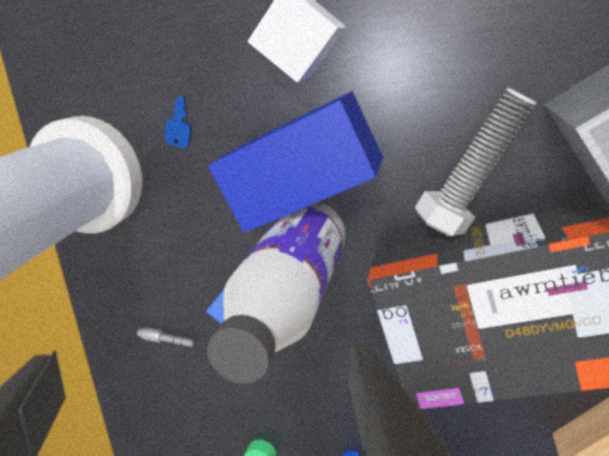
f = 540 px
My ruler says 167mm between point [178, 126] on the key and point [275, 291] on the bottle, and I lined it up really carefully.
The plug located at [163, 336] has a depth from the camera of 434mm.
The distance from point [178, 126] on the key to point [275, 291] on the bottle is 167mm.
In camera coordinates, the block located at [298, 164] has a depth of 315mm.
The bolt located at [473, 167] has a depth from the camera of 320mm.
